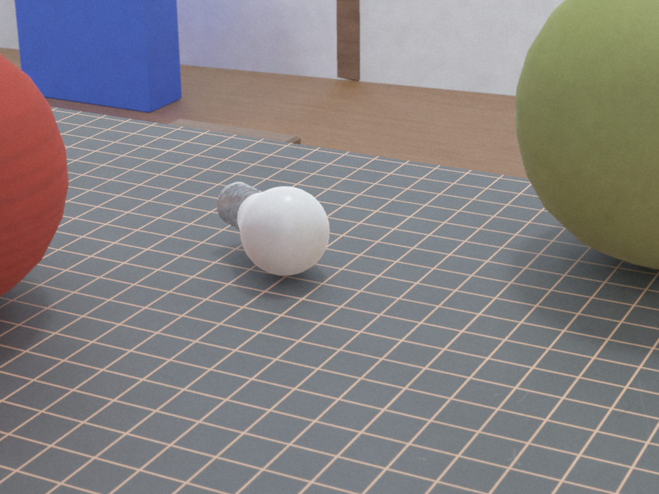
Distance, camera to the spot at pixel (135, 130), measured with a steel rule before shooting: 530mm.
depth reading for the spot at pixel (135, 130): 530mm.
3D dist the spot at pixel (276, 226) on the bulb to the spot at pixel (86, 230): 78mm.
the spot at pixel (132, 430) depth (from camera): 317mm.
